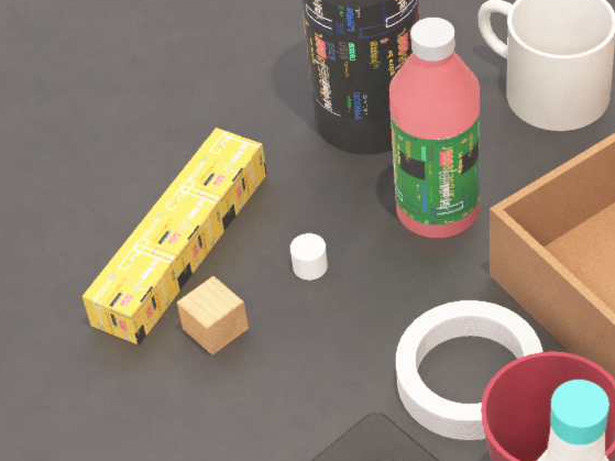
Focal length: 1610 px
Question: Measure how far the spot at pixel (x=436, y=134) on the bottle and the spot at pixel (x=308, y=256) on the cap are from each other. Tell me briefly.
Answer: Approximately 5.3 inches.

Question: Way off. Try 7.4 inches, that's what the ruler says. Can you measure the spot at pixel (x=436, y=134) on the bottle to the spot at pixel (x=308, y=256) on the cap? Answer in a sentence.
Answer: The stated value is 7.4 inches.

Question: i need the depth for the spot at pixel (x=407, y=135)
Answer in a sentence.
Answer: The camera is 62.3 inches from the spot at pixel (x=407, y=135).

